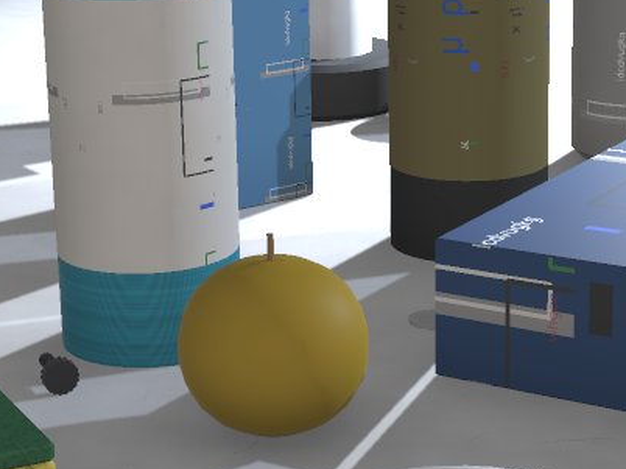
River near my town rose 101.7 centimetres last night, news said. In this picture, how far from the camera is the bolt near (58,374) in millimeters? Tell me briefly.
Estimated at 758 mm.
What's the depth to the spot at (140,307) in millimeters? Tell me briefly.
Somewhere near 782 mm.
